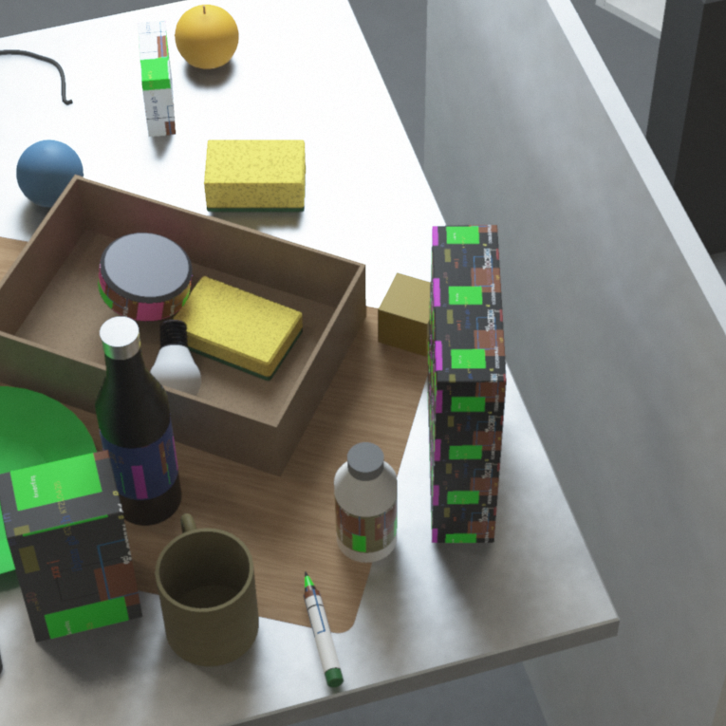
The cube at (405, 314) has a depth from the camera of 1.8 m.
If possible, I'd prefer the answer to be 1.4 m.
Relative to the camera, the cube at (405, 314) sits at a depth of 1.8 m.
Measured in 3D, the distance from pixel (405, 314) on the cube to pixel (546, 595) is 0.3 m.
